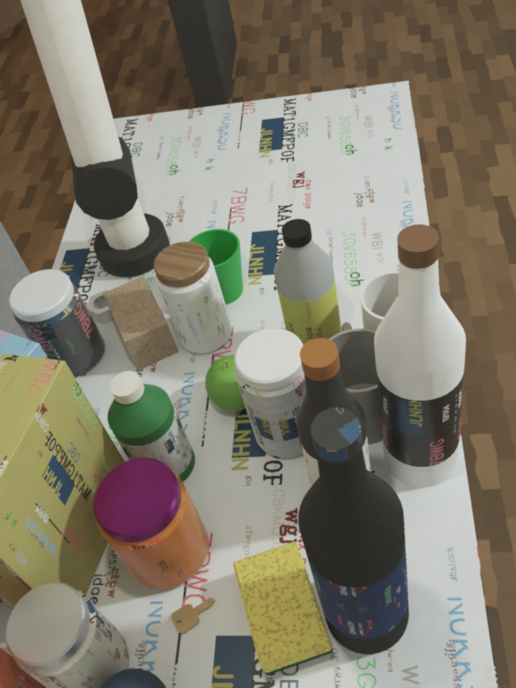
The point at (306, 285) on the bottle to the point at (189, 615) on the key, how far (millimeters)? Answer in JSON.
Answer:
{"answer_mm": 345}
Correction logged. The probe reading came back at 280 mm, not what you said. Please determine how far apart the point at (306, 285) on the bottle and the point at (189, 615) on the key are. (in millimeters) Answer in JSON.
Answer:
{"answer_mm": 280}
